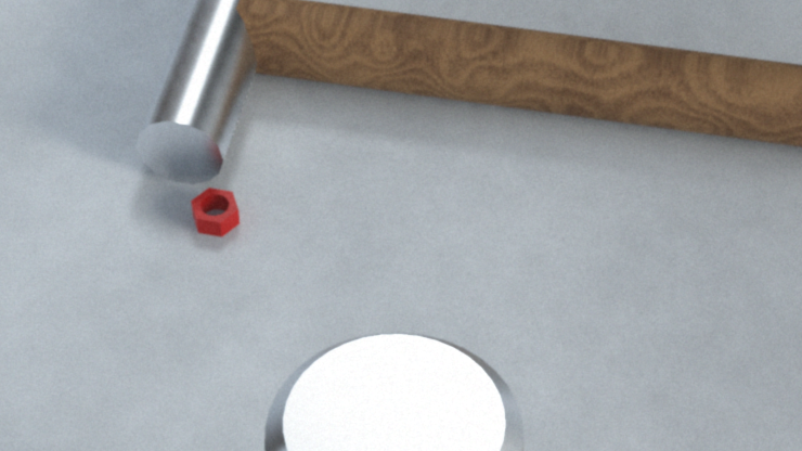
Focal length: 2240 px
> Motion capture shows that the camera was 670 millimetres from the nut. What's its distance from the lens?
670 millimetres from the camera.
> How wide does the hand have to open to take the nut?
13 millimetres wide.
